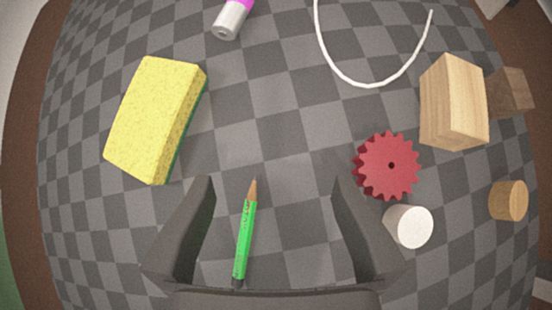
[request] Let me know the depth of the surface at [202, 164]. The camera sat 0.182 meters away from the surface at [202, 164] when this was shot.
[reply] 0.182 meters
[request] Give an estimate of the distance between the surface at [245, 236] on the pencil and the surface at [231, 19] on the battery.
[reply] about 0.186 meters
